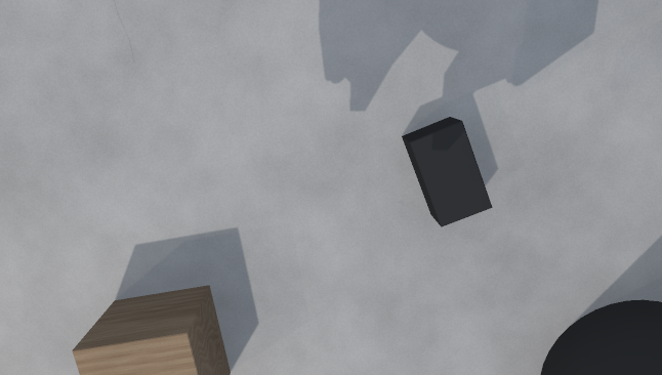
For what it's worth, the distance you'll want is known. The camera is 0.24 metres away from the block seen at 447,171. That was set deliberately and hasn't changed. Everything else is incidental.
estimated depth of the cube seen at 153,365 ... 0.22 metres
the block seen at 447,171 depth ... 0.24 metres
